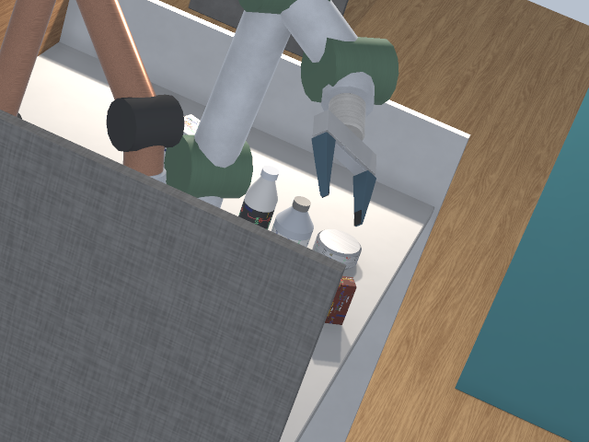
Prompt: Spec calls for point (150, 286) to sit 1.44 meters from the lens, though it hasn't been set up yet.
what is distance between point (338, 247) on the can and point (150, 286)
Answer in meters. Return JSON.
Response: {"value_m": 0.89}

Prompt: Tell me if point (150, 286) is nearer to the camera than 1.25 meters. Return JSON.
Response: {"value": false}

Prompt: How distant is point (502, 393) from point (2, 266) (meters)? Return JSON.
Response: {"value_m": 2.31}

